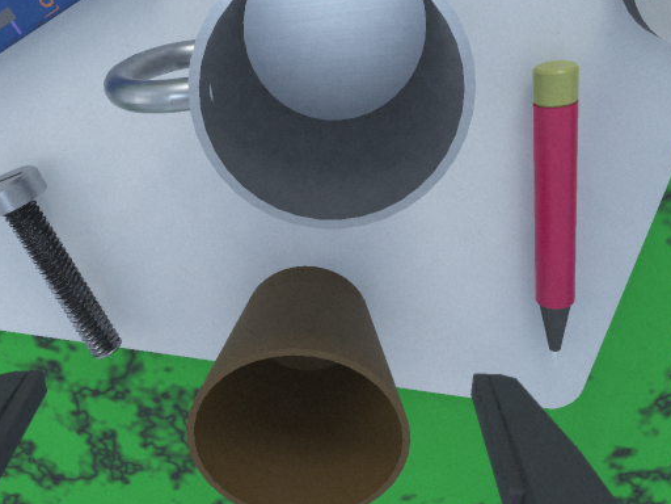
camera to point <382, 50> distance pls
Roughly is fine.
29 cm.

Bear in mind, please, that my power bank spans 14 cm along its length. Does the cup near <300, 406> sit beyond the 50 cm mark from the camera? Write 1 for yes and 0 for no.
0

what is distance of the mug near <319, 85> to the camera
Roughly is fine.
30 cm.

